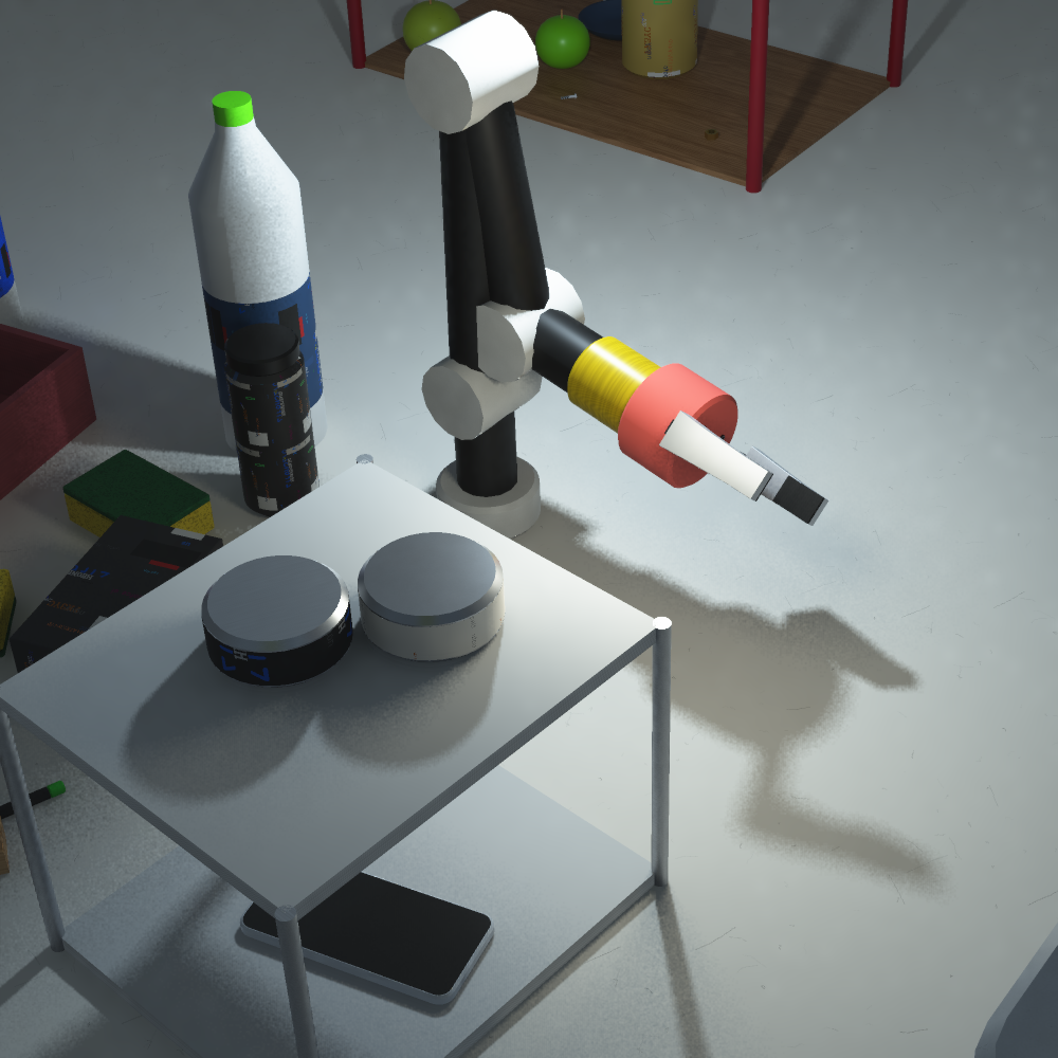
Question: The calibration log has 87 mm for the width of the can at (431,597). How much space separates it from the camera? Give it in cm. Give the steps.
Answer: True span ≈ 8.7 cm, as given
Edge pixels: (359, 597), (504, 597)
Span in pixels = 504 − 359 = 145 px
Focal length ≈ 2010 px
Distance from the camera = focal length × true span / span in pixels = 2010 × 8.7 / 145 = 120.6 cm
